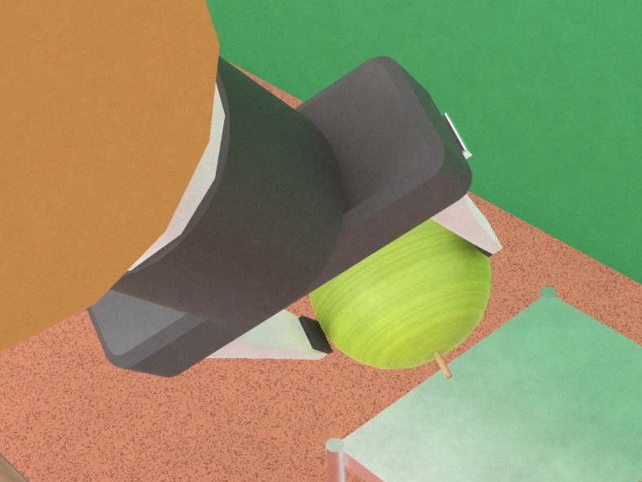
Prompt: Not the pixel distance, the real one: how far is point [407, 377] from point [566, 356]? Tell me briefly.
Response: I'd say 1.06 metres.

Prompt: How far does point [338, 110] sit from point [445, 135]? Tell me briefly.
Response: The distance is about 0.03 metres.

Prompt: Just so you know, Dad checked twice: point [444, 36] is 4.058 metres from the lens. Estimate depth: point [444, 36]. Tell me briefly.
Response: Depth: 4.058 metres.

